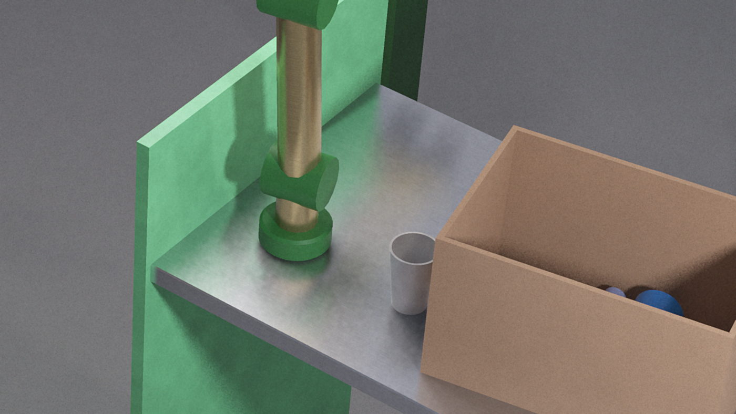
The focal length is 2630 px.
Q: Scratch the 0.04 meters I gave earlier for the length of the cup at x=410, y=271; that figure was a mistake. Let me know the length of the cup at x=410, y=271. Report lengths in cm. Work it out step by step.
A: Distance ≈ 339.0 cm
Opposite edges: (404, 313), (413, 231)
Span in pixels = √((413 - 404)² + (313 - 231)²) = 82 px
Physical span = distance × span in pixels / focal length = 339.0 × 82 / 2630 = 10.6 cm
